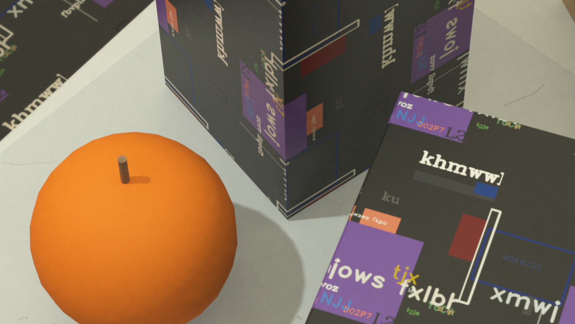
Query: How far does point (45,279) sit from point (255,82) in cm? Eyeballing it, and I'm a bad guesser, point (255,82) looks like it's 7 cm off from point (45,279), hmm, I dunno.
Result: It's about 8 cm.
